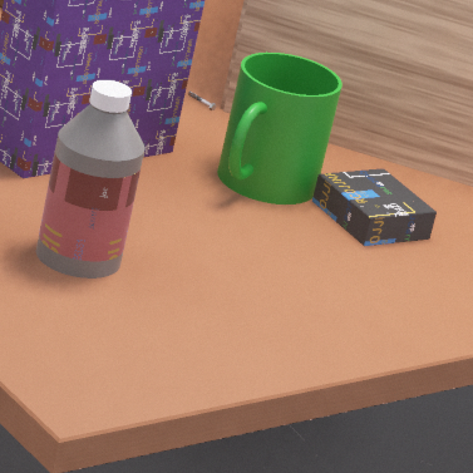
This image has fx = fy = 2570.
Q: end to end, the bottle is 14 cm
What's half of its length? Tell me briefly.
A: It works out to 7 cm.
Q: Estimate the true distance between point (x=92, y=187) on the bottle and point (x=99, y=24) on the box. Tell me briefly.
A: It comes to 18 cm.
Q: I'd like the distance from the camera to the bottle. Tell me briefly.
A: It's 177 cm away.
